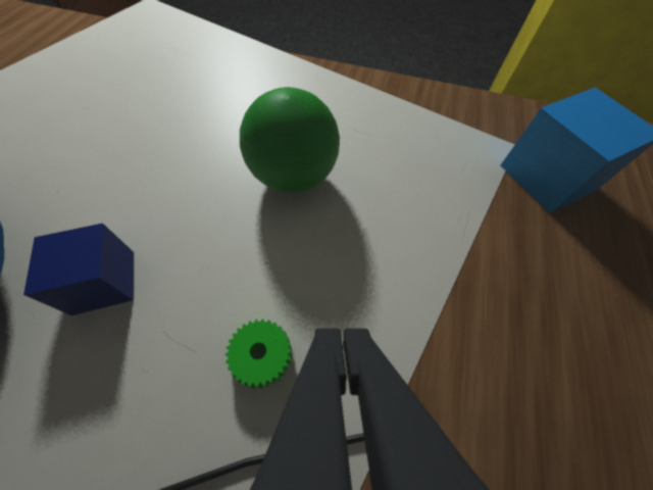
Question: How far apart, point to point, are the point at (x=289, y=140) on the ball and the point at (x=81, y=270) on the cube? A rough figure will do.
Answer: 13 cm.

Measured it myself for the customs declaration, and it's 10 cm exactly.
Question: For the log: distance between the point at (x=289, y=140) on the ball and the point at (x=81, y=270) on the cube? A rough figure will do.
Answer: 10 cm.

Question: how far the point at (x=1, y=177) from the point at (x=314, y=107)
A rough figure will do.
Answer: 19 cm.

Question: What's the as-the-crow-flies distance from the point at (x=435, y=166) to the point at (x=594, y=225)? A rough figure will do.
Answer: 9 cm.

